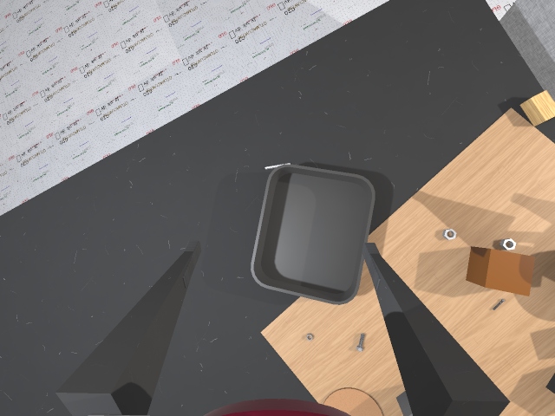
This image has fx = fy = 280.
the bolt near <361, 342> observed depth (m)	0.45
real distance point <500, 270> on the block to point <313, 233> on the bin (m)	0.27
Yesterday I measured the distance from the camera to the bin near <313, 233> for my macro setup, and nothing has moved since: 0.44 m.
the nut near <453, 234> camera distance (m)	0.4
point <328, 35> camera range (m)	0.46
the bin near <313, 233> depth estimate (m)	0.44
